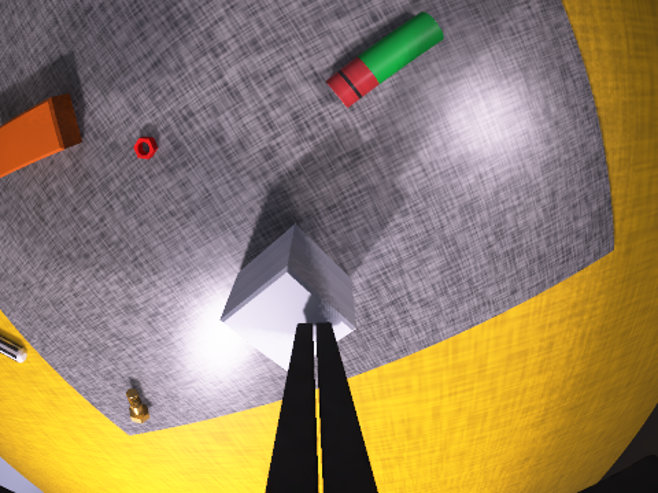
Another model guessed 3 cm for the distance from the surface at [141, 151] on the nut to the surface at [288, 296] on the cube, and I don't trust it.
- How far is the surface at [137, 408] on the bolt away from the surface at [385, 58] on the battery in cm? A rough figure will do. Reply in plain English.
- Somewhere around 28 cm.
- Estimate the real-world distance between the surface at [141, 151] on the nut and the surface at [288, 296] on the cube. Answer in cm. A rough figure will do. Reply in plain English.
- Looks like 10 cm.
